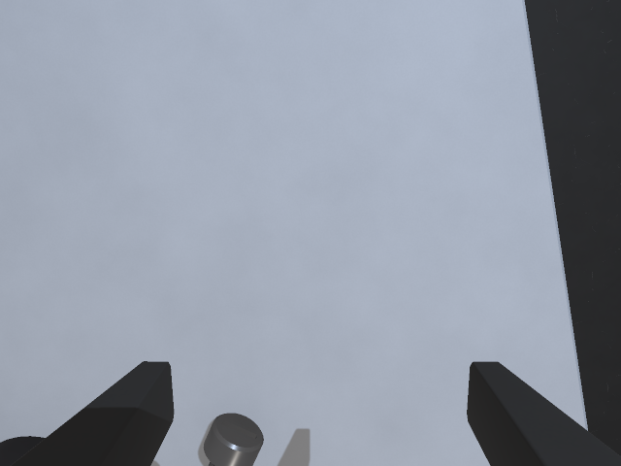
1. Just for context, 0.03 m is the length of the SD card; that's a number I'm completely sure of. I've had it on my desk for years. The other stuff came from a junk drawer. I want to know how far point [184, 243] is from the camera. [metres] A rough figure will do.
around 0.26 m
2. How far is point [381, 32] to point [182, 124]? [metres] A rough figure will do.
around 0.11 m
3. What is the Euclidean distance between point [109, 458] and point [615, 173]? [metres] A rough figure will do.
around 1.27 m
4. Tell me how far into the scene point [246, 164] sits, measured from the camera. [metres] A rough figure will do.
around 0.25 m
